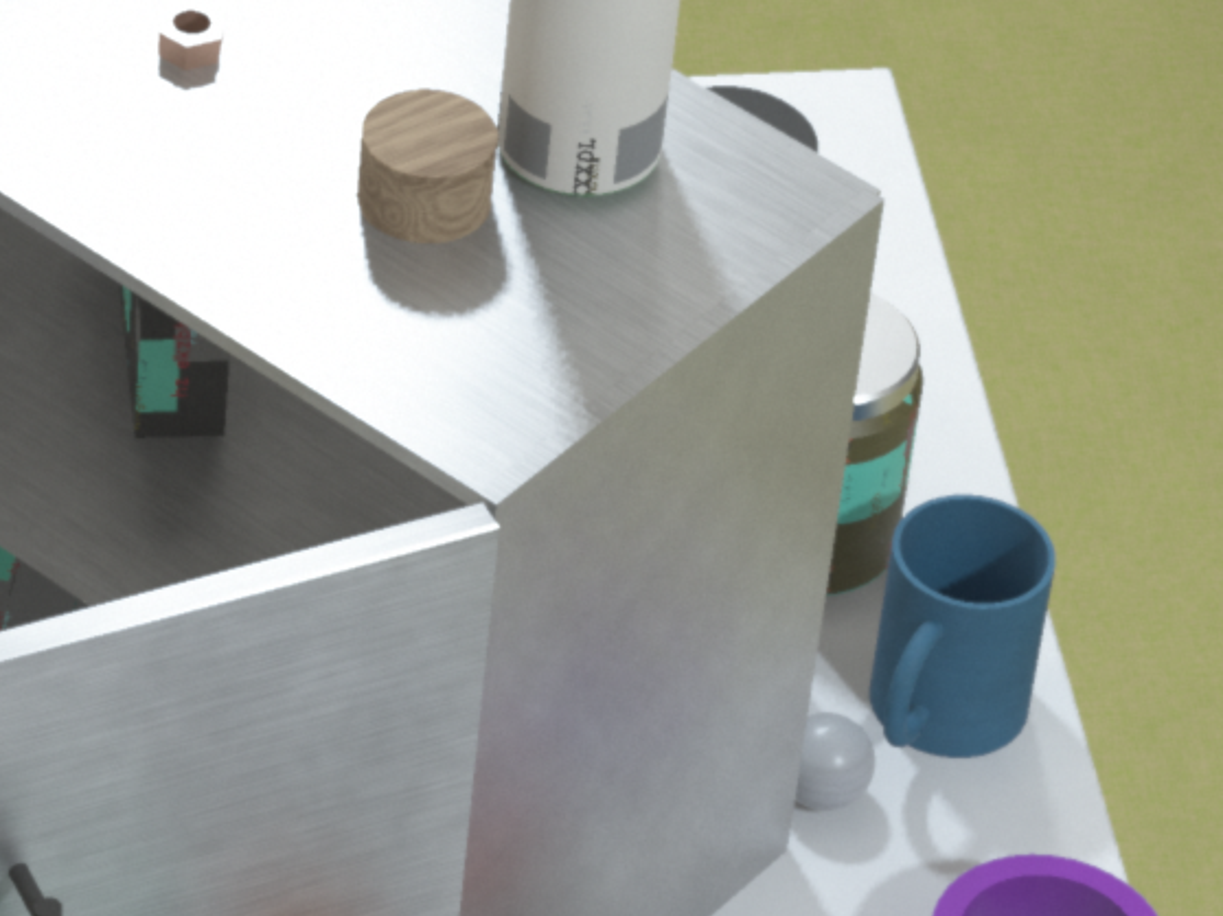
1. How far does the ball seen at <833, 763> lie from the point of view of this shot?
I'd estimate 2.92 m.
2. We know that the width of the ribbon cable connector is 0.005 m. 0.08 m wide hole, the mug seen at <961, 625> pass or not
Yep
